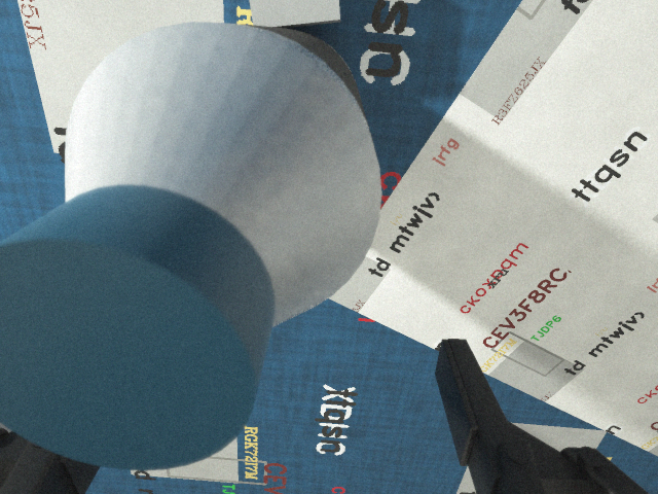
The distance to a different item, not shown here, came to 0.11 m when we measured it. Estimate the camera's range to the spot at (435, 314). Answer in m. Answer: The spot at (435, 314) sits about 0.22 m away.
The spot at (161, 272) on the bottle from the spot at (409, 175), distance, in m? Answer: Close to 0.16 m.
